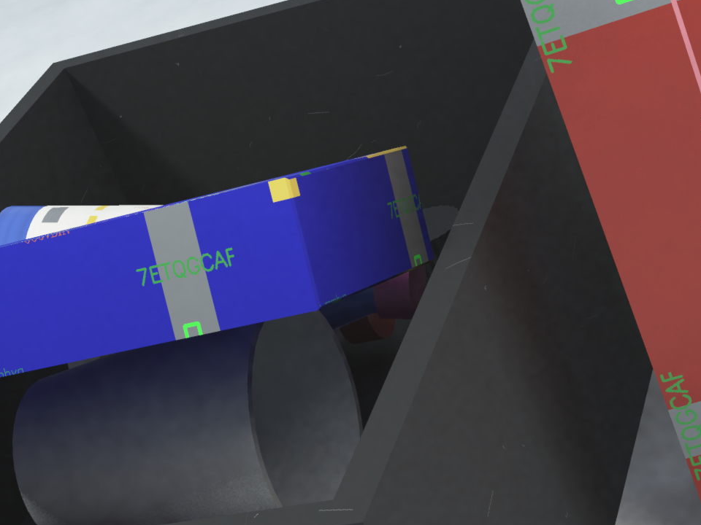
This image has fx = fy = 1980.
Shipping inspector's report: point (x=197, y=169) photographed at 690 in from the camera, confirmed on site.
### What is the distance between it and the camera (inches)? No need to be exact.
I think there's been a mix-up: it looks like 34 in, not 690 in.

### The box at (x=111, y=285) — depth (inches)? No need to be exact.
23 in.

